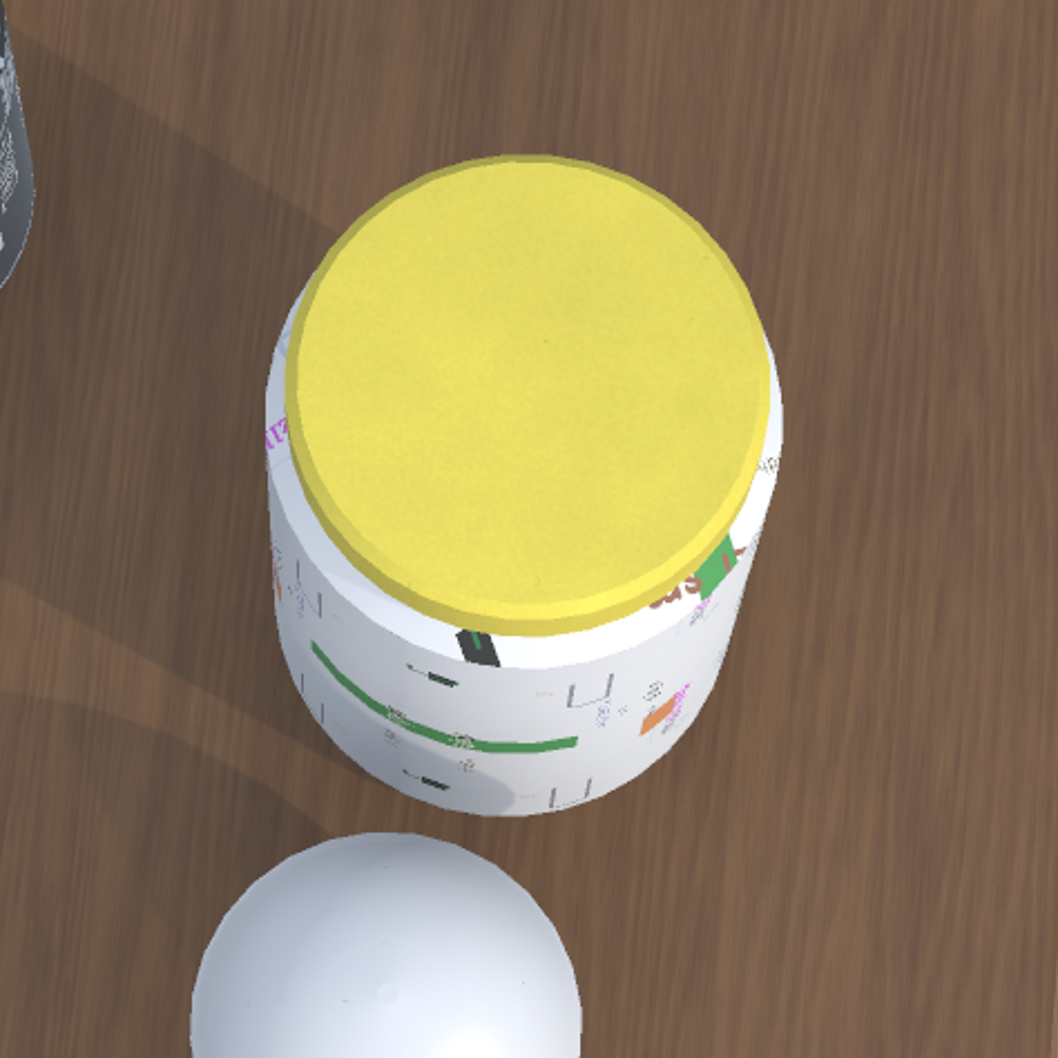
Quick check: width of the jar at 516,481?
8 cm

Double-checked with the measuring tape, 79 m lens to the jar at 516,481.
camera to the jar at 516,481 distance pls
That 79 m doesn't fit this picture. I'd estimate 79 cm.

